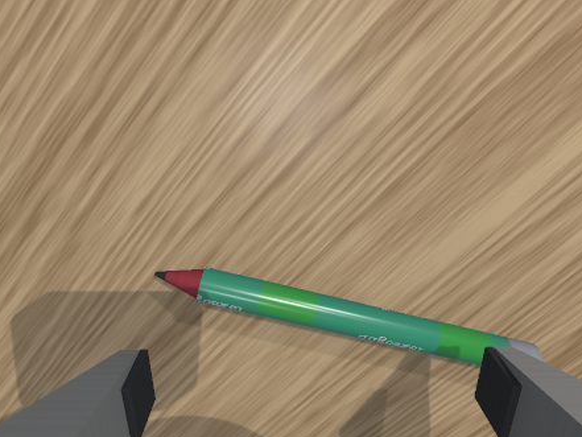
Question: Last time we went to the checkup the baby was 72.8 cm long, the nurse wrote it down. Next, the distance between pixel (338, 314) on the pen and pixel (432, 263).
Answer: 3.3 cm

